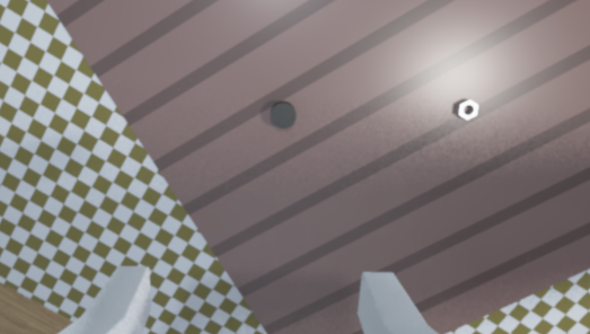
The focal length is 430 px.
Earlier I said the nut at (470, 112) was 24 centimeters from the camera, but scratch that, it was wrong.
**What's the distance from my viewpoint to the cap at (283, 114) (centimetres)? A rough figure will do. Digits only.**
32

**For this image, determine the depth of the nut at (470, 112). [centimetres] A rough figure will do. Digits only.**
34

